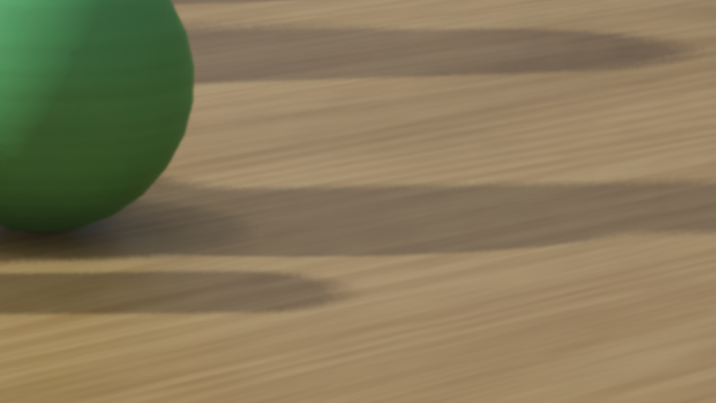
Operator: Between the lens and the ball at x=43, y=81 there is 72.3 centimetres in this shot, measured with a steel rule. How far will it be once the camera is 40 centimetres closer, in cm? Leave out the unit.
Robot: 32.3
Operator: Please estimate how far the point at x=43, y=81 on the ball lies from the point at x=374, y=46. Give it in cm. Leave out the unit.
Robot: 35.1
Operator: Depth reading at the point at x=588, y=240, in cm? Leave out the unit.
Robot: 76.4
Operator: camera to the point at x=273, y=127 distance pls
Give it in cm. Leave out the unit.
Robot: 90.9
